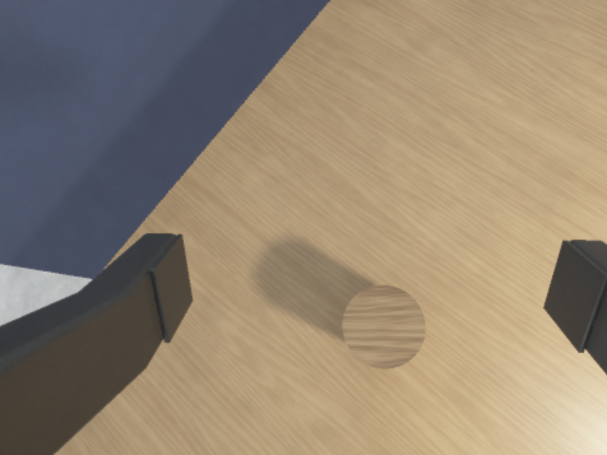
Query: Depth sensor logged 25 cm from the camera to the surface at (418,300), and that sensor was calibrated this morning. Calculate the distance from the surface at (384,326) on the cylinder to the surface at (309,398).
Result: around 8.9 cm
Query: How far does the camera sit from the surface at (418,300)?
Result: 25 cm
